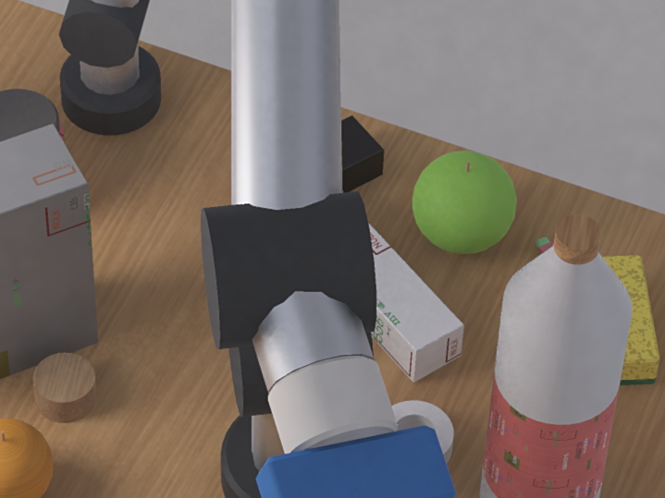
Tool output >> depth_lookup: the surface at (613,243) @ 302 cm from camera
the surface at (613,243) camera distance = 302 cm.
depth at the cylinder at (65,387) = 283 cm.
